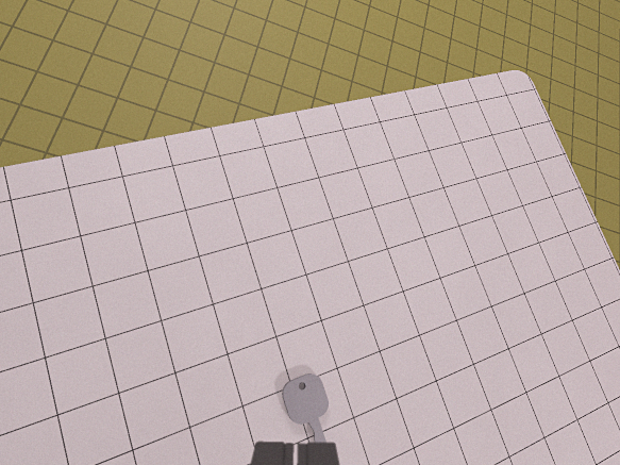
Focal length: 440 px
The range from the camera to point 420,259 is 28.3 centimetres.
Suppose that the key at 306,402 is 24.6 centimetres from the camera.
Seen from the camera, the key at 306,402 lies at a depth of 24.6 centimetres.
